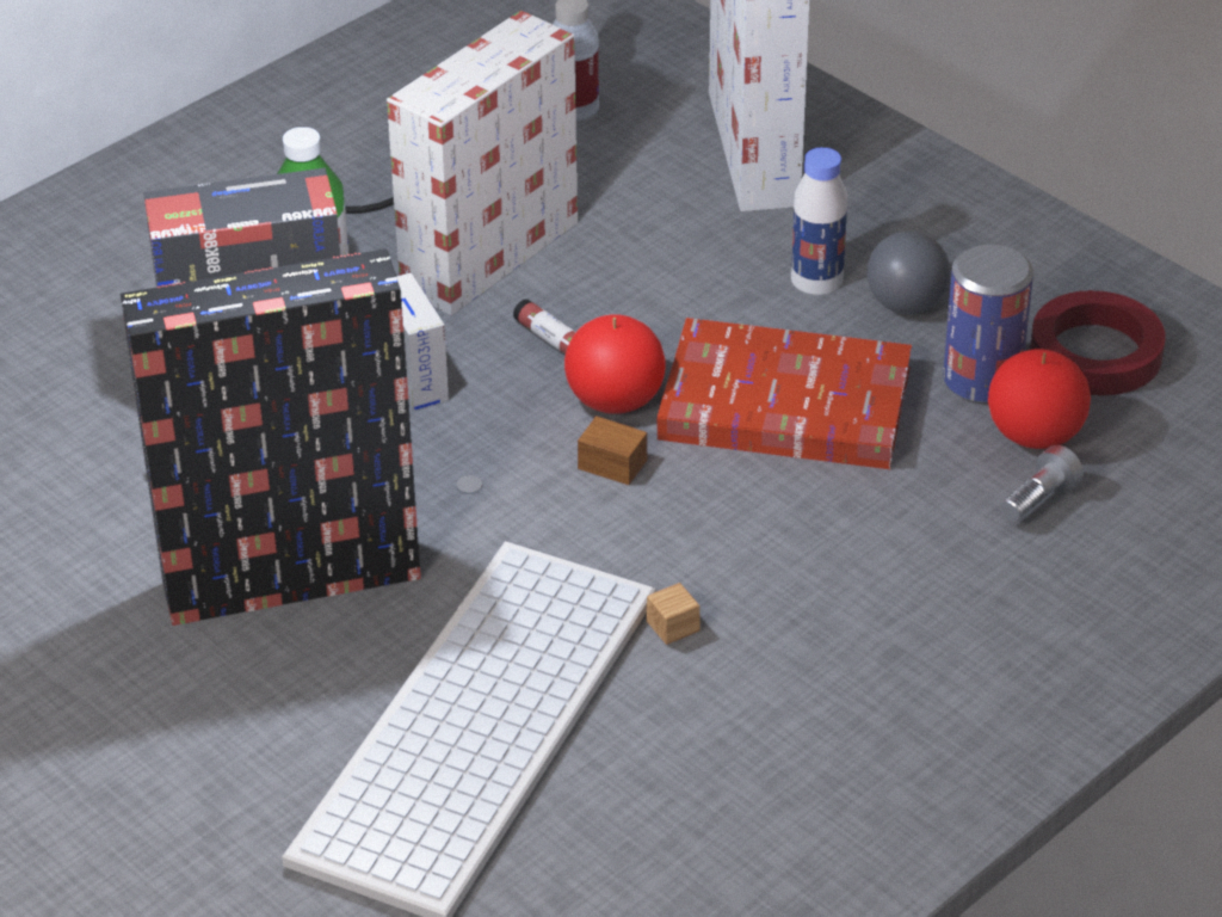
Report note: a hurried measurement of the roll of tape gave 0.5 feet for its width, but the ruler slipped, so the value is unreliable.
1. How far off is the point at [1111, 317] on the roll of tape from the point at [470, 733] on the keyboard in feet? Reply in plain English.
Around 2.4 feet, point to point.
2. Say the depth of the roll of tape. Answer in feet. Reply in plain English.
8.4 feet.
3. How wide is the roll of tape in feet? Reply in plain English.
0.4 feet
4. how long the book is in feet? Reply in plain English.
0.6 feet.
